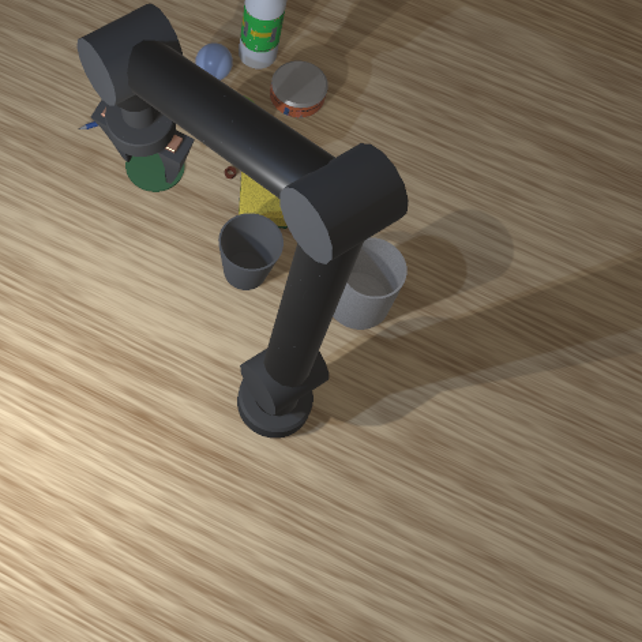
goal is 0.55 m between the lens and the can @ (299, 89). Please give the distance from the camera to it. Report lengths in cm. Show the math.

Physical size ≈ 8.4 cm
Endpoints: (270, 89), (326, 89)
Apparent size = 326 - 270 = 56 px
Focal length ≈ 1050 px
Depth = focal length × physical size / apparent size = 1050 × 8.4 / 56 = 157.5 cm
